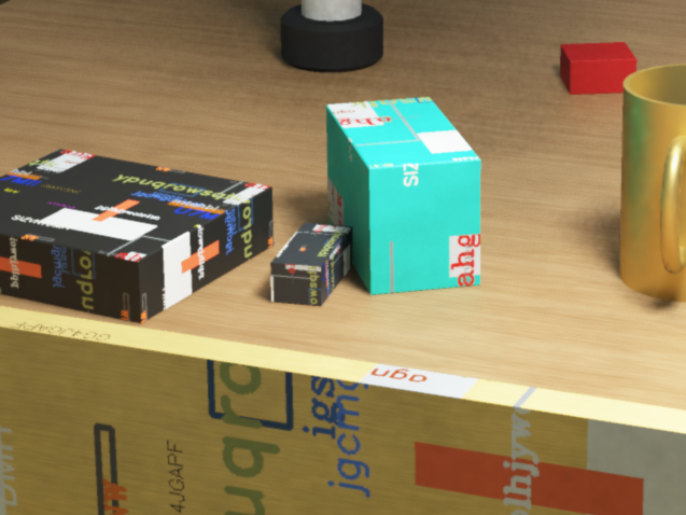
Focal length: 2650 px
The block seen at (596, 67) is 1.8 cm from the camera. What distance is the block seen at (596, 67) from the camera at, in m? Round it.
It looks closer to 1.8 metres, so I'd double-check that 1.8 cm.

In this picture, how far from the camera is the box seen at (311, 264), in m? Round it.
1.5 metres

